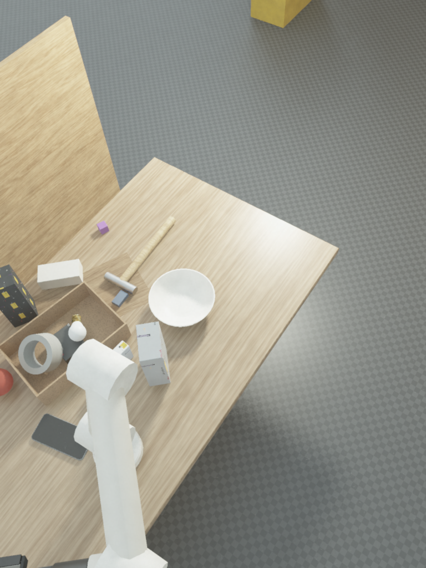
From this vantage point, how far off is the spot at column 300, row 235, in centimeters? 162.8
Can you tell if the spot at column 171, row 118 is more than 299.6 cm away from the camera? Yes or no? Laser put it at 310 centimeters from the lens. Yes.
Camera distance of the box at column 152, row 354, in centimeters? 133.9
